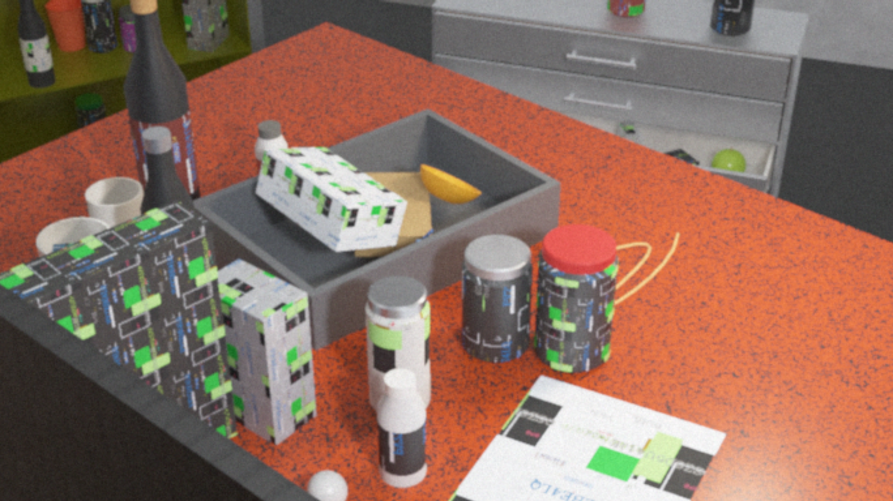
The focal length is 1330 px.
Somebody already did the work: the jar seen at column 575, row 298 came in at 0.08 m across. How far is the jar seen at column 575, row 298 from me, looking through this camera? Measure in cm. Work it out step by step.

Real size = 8.0 cm (from the question)
Opposite edges: (537, 296), (614, 300)
Size in pixels = √((614 - 537)² + (300 - 296)²) = 77 px
Distance from the camera = focal length · real size / size in pixels = 1330 · 8.0 / 77 = 138.2 cm
